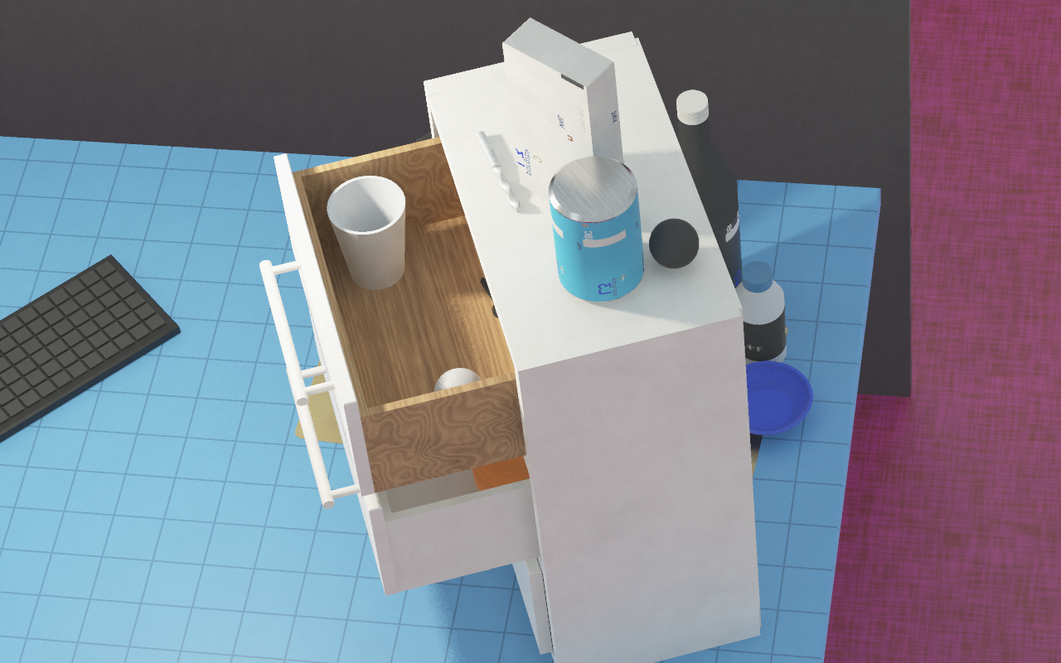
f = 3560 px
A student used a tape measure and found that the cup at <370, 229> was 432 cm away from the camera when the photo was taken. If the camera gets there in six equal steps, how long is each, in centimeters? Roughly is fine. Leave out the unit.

72

